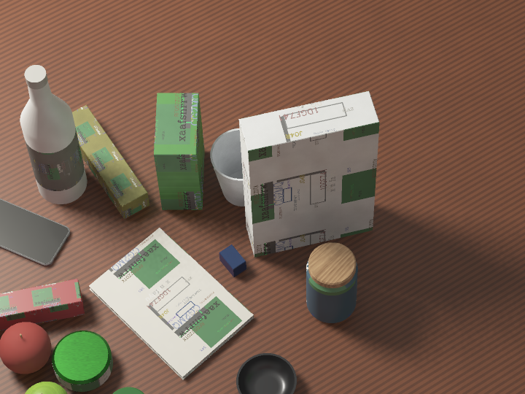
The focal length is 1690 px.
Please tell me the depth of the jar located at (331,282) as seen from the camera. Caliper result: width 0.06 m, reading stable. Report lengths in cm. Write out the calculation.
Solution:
Physical span = 6.0 cm (given)
Opposite edges: (306, 282), (356, 282)
Span in the image = 356 − 306 = 50 px
Depth = focal length × physical span / span in the image = 1690 × 6.0 / 50 = 202.8 cm
